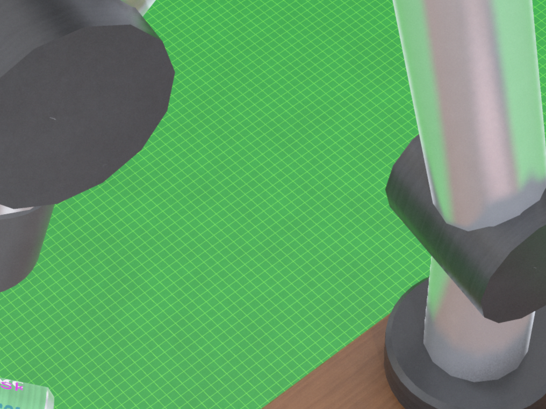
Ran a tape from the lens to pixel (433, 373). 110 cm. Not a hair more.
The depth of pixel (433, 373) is 110 cm.
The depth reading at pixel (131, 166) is 211.7 cm.
